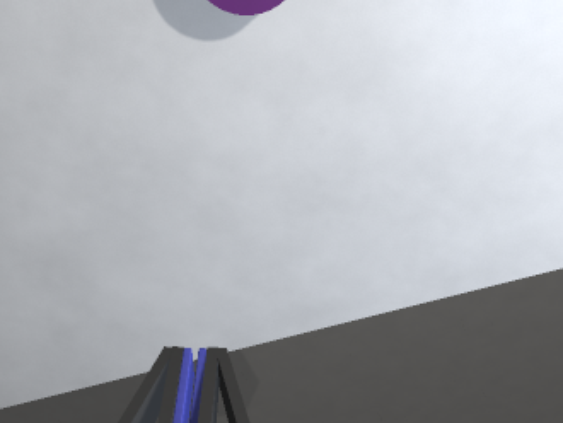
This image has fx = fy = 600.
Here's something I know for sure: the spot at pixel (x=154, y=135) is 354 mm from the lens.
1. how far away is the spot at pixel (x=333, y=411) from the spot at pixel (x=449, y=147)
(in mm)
1789
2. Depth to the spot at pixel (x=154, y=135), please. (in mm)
354
